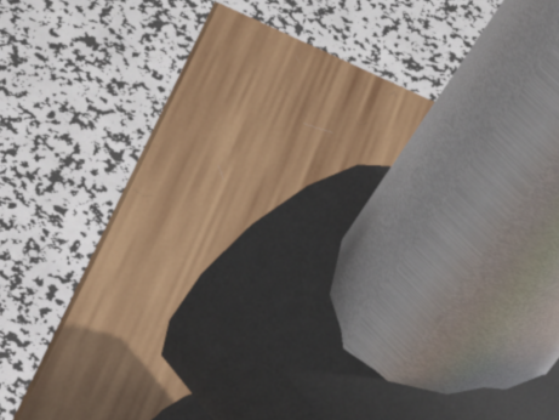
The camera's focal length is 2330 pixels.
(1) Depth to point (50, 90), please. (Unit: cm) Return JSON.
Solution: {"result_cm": 198.2}
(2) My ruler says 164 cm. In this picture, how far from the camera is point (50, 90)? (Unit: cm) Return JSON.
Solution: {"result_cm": 164}
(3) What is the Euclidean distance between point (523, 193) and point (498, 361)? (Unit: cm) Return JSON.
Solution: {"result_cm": 5}
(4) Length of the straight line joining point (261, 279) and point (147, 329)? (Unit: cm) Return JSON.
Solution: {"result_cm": 14.2}
